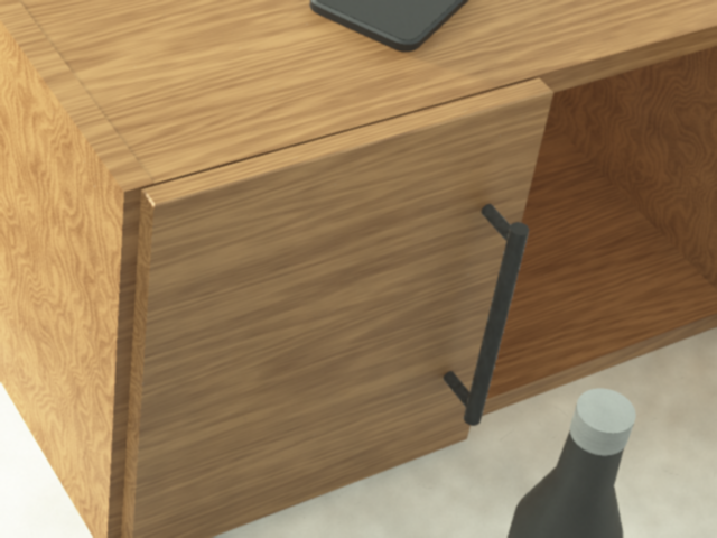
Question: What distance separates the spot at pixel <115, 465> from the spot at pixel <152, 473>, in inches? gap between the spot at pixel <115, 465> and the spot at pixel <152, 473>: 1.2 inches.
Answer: 1.2 inches

